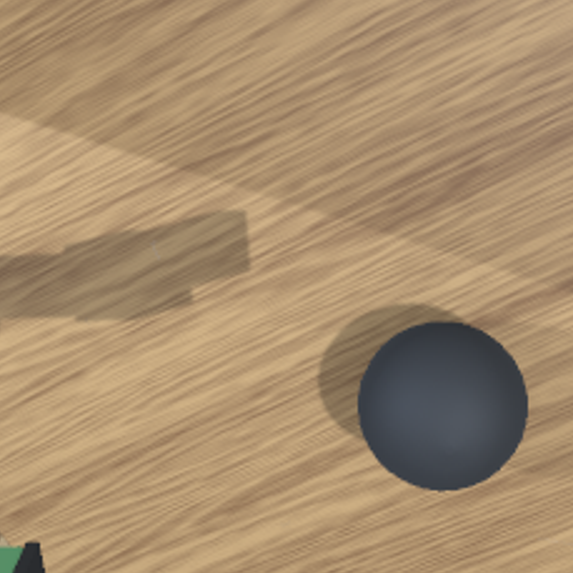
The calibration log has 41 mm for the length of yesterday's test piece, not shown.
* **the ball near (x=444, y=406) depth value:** 306 mm
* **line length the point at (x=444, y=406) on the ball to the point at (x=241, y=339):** 86 mm
